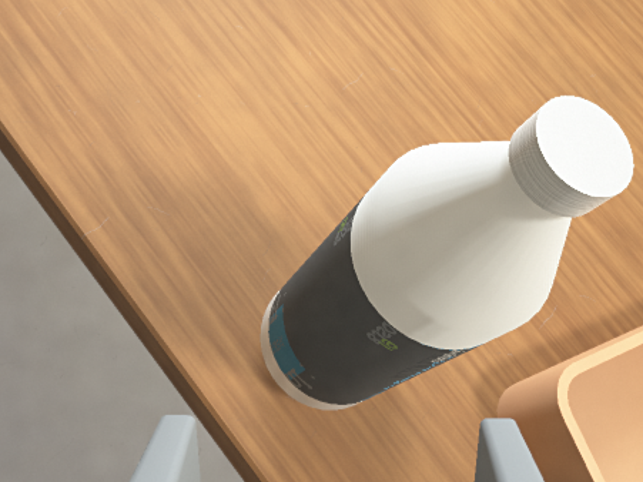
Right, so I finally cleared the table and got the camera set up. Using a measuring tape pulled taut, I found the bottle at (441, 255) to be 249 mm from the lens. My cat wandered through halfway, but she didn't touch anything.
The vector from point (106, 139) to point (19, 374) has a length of 778 mm.
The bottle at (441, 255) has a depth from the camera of 249 mm.
